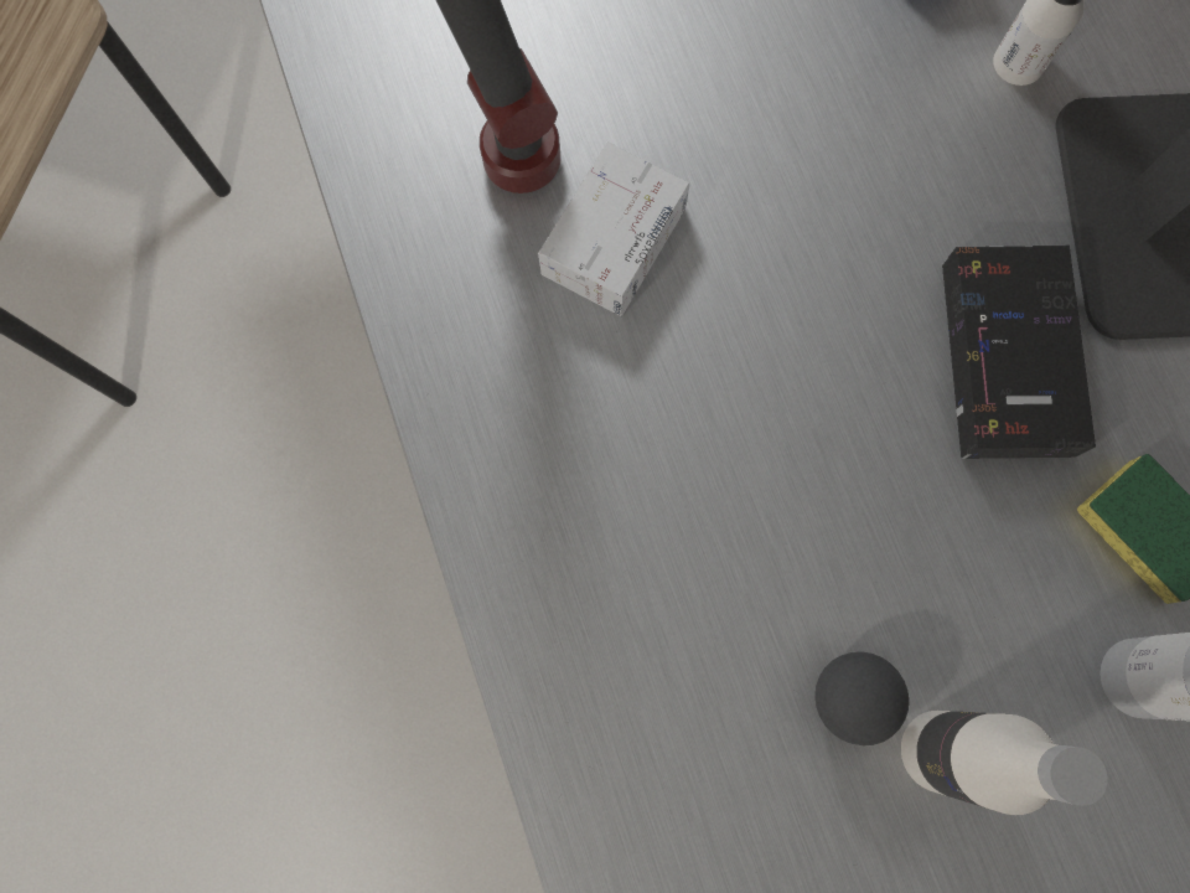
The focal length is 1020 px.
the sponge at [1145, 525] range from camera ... 0.776 m
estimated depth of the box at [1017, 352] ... 0.8 m
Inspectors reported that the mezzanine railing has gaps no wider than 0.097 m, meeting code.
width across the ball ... 0.064 m
